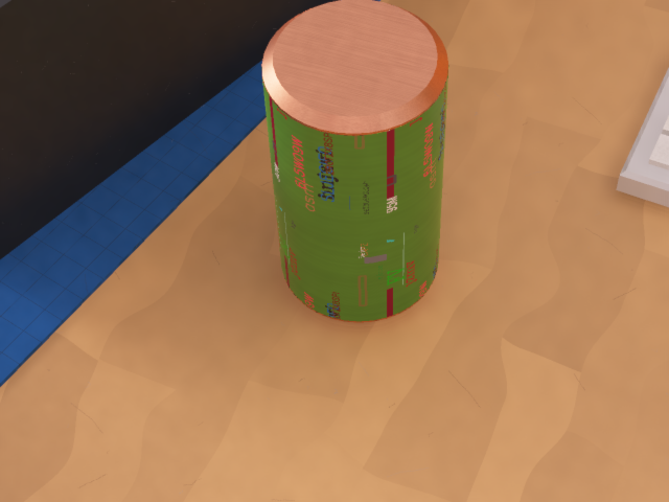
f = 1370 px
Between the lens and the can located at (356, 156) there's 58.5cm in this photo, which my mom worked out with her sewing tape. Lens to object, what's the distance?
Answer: 58.5cm
